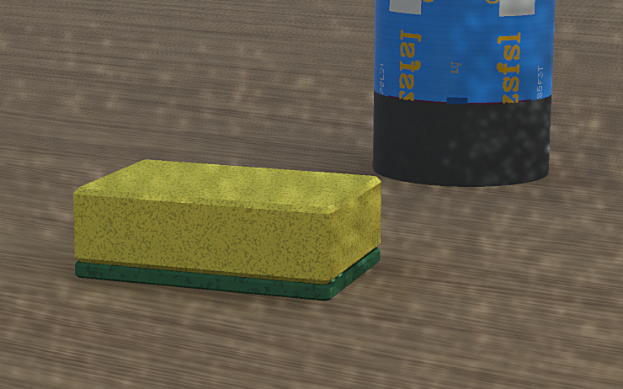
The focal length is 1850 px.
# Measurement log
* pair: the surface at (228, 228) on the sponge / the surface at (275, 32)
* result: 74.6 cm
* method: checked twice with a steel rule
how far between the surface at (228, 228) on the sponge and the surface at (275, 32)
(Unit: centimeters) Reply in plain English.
It comes to 74.6 cm.
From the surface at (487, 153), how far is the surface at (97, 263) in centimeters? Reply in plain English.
Straight line: 22.3 cm.
